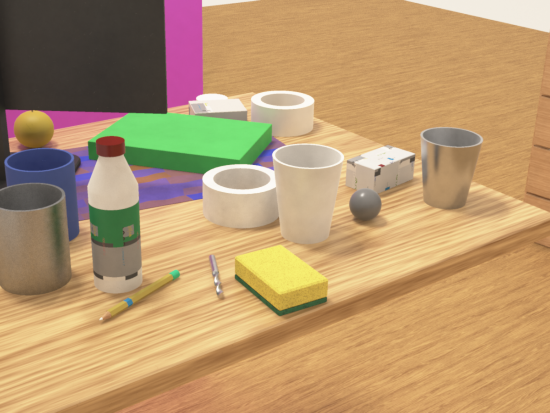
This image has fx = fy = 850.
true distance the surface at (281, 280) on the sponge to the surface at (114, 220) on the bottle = 188 millimeters.
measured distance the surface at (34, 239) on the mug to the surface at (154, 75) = 345 millimeters.
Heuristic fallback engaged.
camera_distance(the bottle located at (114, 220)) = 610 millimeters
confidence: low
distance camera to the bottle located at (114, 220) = 900 millimeters.
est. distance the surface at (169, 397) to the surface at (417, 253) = 1142 millimeters.
